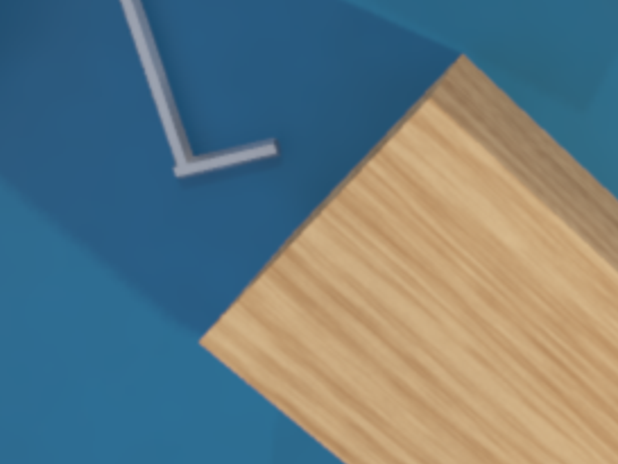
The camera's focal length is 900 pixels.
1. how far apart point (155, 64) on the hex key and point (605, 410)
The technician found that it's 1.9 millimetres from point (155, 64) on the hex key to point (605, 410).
It looks closer to 116 millimetres, so I'd double-check that 1.9 millimetres.
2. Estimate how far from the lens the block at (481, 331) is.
about 142 millimetres
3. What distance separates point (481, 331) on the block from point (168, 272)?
about 93 millimetres
